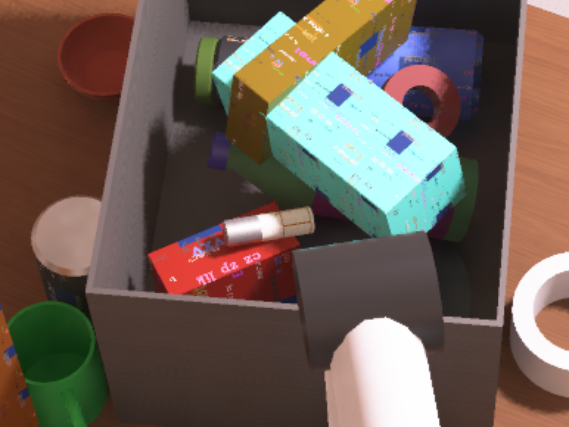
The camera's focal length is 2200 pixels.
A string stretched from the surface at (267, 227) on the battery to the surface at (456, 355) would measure 0.6 feet.
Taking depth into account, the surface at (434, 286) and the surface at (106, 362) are 1.7 feet apart.
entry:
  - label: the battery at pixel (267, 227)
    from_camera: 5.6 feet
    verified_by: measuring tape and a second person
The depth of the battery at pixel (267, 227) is 5.6 feet.
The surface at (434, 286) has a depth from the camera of 4 feet.
